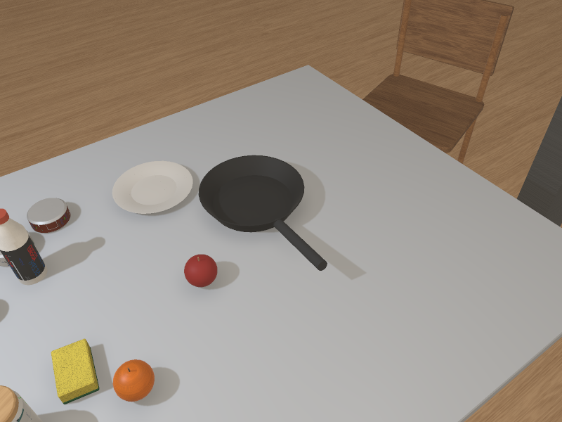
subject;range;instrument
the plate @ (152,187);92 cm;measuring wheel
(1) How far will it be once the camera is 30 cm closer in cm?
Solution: 62
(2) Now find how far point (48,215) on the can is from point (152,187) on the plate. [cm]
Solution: 18.5
